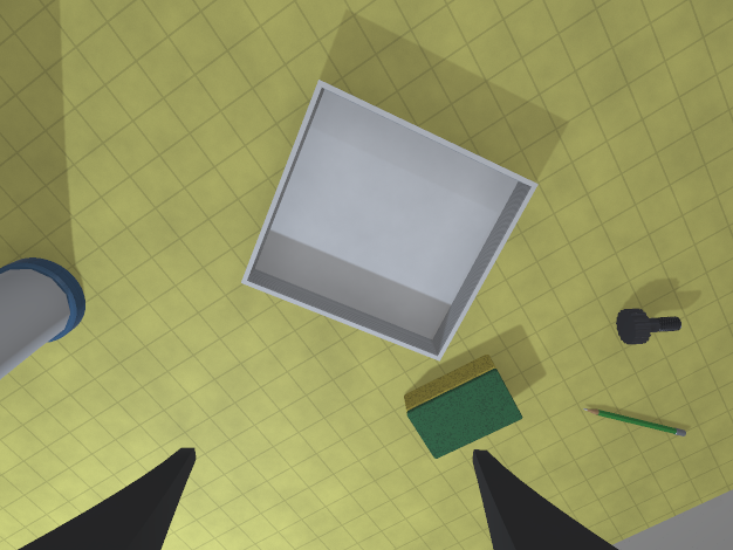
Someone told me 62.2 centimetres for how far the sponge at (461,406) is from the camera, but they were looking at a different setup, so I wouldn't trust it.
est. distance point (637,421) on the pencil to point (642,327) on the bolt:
14.7 centimetres.
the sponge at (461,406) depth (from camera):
50.5 centimetres.
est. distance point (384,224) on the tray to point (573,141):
20.2 centimetres.
